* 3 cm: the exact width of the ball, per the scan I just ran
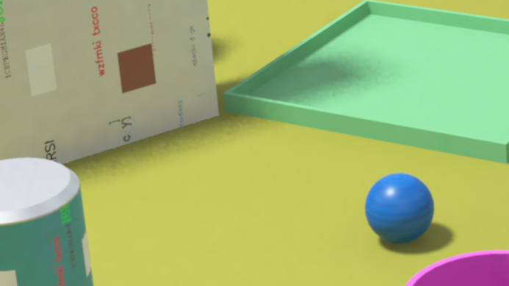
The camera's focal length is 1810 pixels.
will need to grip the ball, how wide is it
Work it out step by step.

Real size = 3.0 cm, as given
Answer: 3.0 cm
